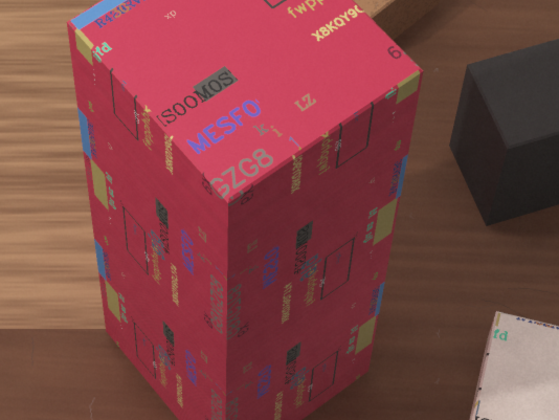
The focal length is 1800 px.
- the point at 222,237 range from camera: 483 millimetres.
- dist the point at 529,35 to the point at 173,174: 284 millimetres.
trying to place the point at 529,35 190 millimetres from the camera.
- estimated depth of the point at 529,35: 732 millimetres.
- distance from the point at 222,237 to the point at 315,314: 97 millimetres.
